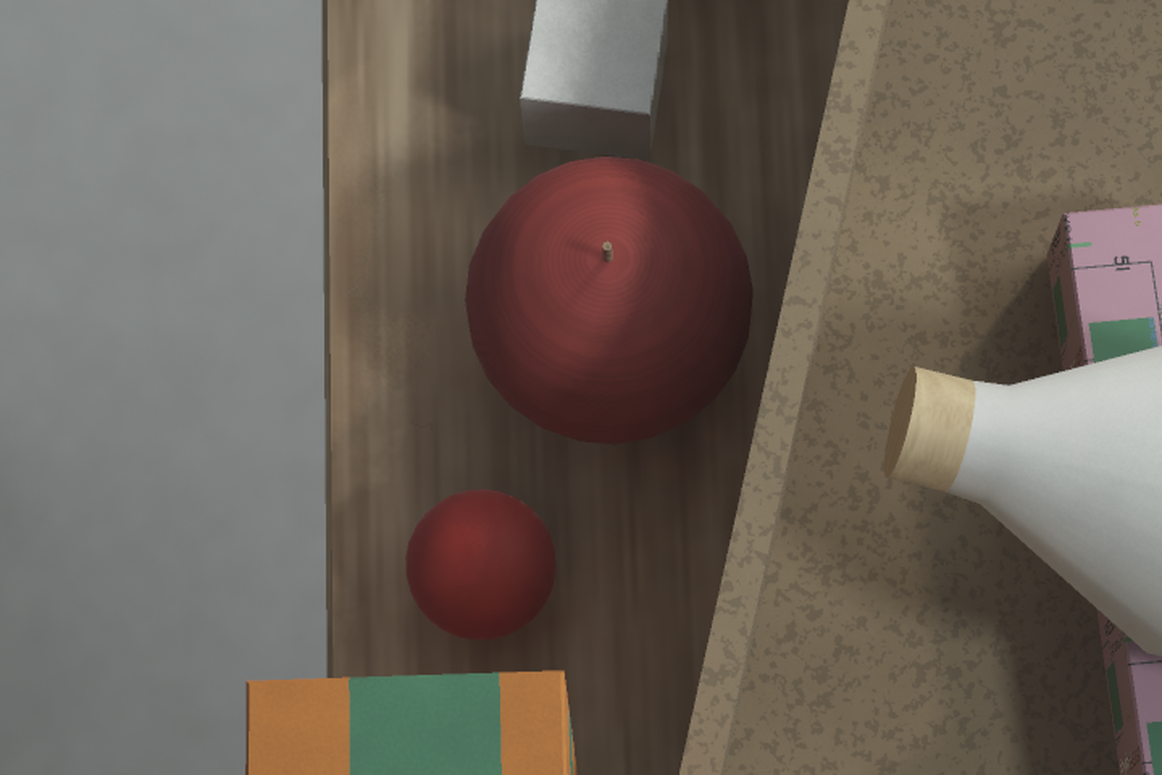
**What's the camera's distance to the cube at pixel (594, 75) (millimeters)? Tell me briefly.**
Roughly 884 millimeters from the viewpoint.

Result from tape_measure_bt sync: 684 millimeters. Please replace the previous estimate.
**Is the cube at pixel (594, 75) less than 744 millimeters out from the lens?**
yes

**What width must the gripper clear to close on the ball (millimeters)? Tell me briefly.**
32 millimeters wide.

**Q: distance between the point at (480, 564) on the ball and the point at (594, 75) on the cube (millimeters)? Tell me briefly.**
It comes to 116 millimeters.

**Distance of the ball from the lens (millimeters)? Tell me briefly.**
Depth: 649 millimeters.

